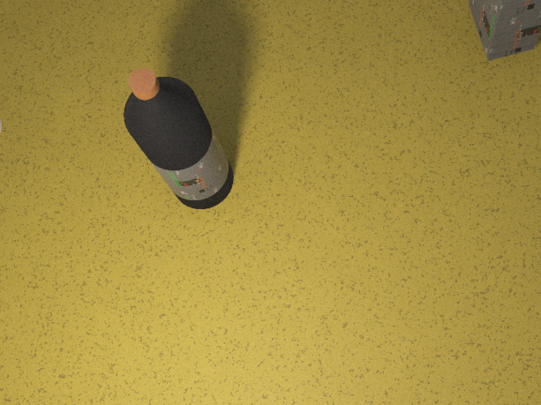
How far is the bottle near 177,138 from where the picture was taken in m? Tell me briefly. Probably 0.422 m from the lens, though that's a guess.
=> Around 0.955 m.
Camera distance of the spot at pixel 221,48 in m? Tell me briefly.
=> Depth: 1.251 m.
